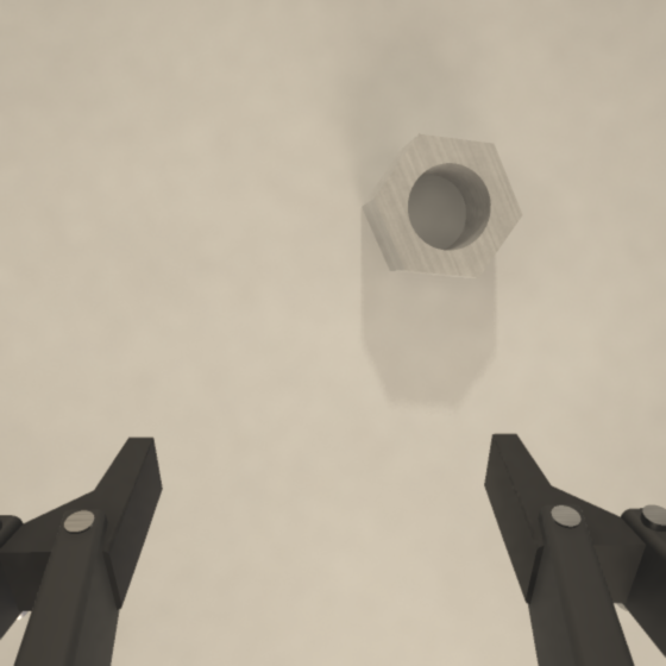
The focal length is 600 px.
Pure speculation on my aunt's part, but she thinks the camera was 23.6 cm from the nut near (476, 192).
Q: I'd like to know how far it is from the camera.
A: Its depth is about 18.1 cm.
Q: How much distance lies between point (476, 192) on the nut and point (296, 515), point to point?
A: approx 11.7 cm
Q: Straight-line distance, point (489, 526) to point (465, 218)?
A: Around 10.4 cm, point to point.
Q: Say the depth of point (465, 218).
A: 19.4 cm, roughly.
